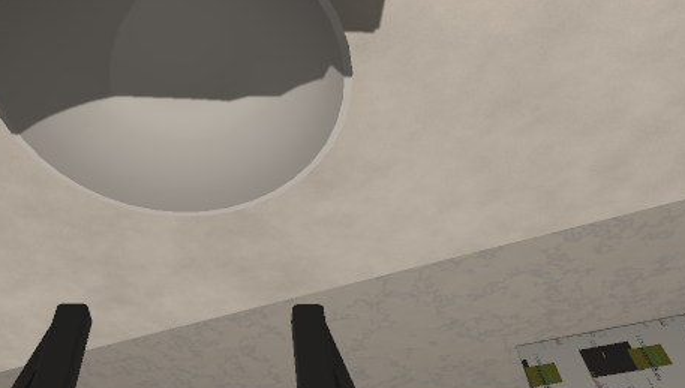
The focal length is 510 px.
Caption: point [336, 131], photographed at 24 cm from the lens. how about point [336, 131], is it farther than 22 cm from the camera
Yes
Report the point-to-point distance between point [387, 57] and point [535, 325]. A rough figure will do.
197 cm
